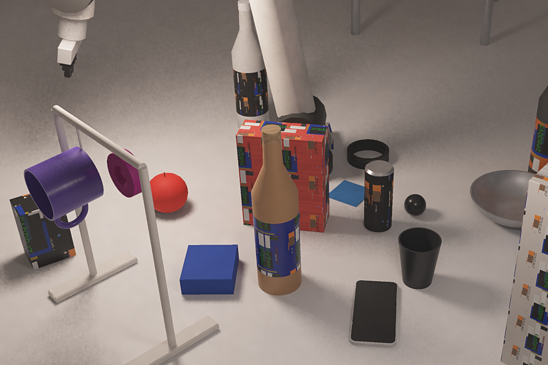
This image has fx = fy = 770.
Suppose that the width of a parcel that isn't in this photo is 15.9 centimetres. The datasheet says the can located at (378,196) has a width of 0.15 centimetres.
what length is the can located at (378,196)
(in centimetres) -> I'd put the can located at (378,196) at 14 centimetres.
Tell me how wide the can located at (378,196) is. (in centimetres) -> 0.15 centimetres can't be right. It looks like about 5.1 centimetres.
